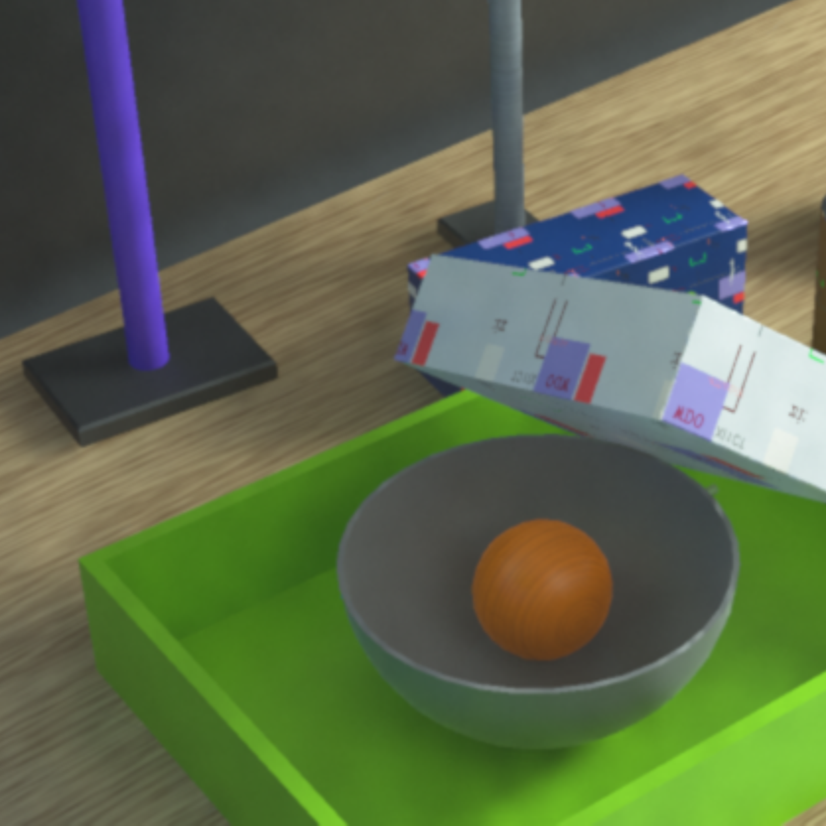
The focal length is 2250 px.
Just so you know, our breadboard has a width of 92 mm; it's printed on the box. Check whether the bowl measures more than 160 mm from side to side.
Yes
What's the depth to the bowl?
About 1193 mm
